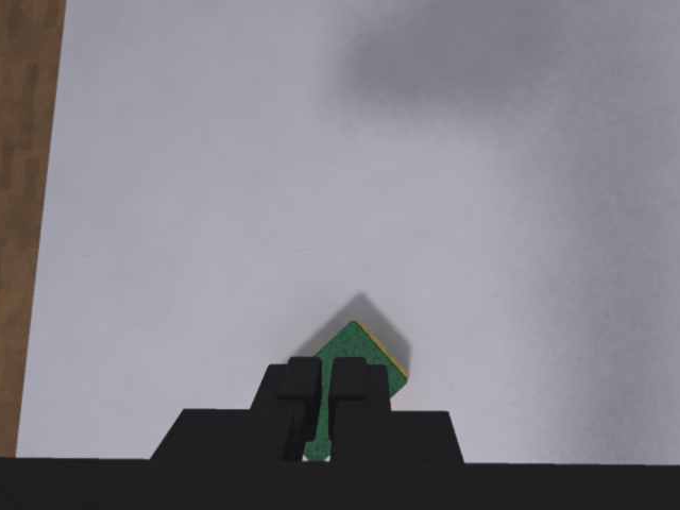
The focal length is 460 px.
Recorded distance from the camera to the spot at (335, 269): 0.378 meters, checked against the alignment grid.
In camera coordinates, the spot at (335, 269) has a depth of 0.378 meters.
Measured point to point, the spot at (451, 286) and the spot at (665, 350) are 0.156 meters apart.
